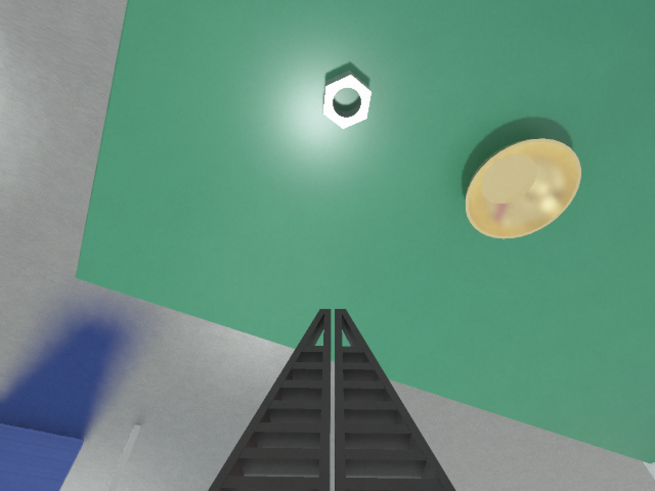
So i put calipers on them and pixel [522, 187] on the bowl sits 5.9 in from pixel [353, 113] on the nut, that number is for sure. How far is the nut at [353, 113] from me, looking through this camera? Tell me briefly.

It's 9.4 in away.

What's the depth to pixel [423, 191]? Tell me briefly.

11.2 in from the camera.

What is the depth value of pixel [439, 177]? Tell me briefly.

The camera is 10.9 in from pixel [439, 177].

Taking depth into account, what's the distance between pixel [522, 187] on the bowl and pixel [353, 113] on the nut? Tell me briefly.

It comes to 5.9 in.

